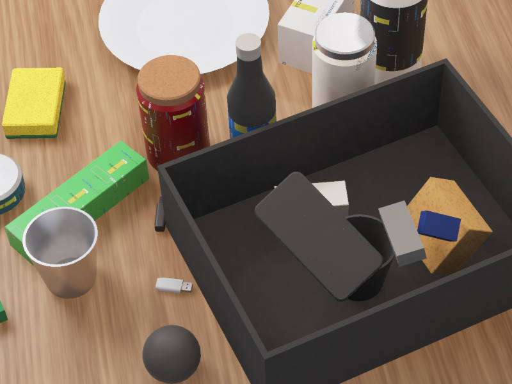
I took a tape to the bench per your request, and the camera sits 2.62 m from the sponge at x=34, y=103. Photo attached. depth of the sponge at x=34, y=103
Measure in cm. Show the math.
Distance = 262.0 cm (your figure)
No estimate is needed, so the answer is 262.0 cm.
